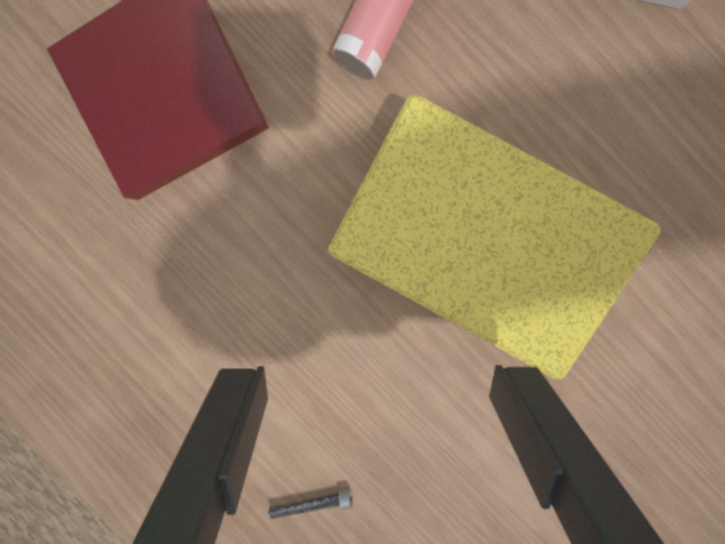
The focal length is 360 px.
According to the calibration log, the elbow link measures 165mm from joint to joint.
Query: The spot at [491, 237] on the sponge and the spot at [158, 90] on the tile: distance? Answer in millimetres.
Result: 162mm
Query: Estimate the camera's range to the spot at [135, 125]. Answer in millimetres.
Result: 167mm
